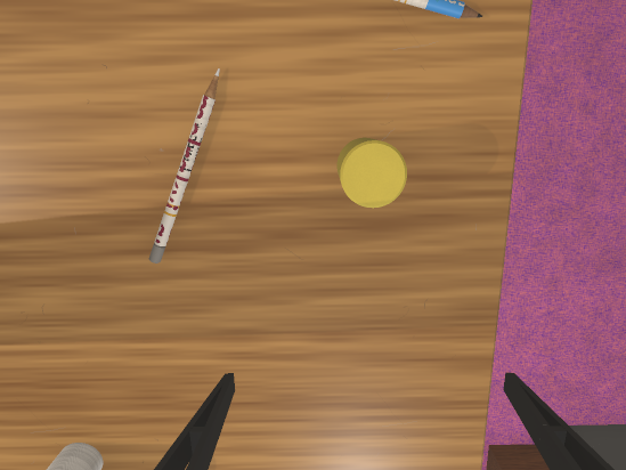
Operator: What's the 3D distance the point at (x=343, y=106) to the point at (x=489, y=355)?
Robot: around 0.201m
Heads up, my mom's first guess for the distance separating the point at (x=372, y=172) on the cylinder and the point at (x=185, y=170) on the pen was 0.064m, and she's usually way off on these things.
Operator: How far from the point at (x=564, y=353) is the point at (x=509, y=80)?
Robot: around 1.196m
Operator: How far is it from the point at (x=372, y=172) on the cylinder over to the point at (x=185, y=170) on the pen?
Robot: around 0.119m
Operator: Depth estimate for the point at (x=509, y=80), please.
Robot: around 0.248m
